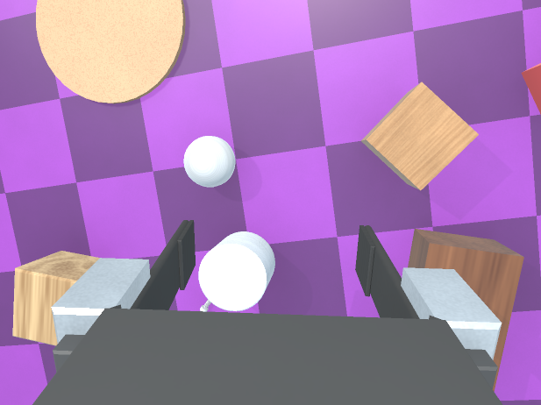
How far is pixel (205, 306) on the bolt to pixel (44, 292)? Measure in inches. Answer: approximately 3.6 inches
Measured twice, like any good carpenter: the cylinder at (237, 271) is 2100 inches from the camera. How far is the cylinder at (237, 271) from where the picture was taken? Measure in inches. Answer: Roughly 8.3 inches. The 2100 inches figure must have the wrong number or unit.
